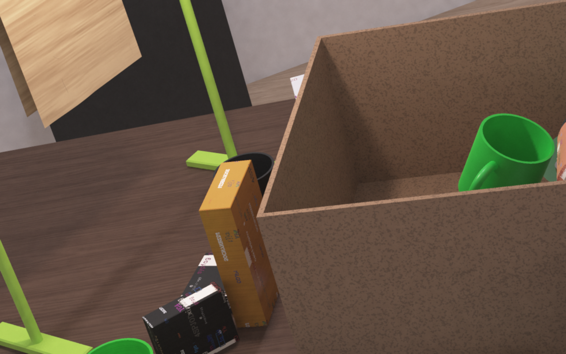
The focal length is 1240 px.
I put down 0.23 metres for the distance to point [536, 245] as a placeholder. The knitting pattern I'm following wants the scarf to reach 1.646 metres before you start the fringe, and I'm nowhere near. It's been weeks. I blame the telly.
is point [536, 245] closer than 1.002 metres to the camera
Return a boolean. False
